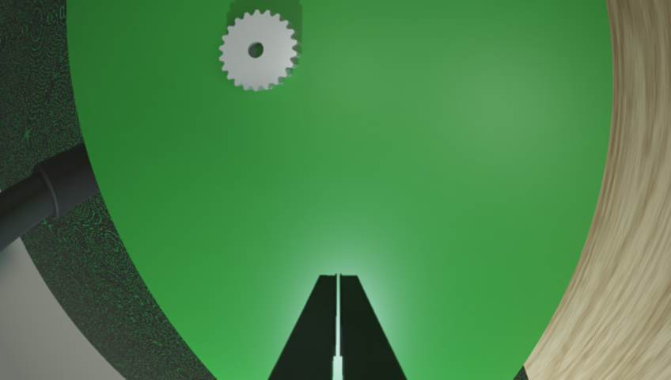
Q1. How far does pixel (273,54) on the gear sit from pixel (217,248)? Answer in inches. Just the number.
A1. 7

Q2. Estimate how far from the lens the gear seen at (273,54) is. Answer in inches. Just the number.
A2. 5.7

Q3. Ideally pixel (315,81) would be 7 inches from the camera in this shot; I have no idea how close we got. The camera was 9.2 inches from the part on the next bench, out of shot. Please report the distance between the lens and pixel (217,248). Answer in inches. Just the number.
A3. 9.1

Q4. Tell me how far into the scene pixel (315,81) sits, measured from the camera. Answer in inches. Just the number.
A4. 6.4

